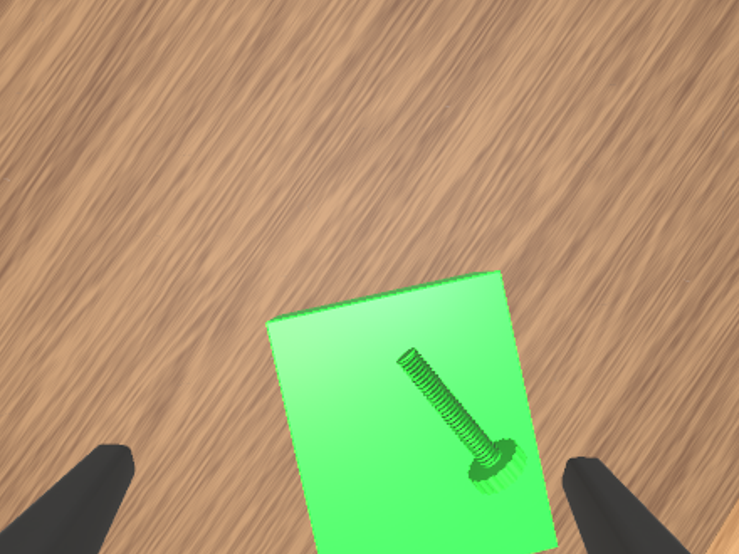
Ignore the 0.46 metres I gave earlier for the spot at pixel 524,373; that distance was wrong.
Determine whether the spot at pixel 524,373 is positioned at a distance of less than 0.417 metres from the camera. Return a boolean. true
